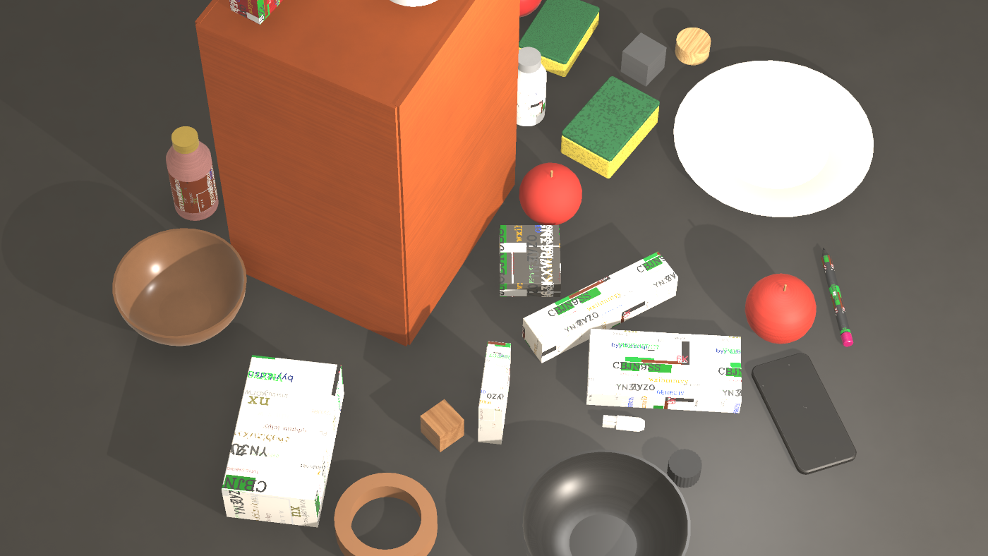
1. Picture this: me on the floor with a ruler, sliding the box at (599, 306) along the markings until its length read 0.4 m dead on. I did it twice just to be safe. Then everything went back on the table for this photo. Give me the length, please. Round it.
0.4 m.
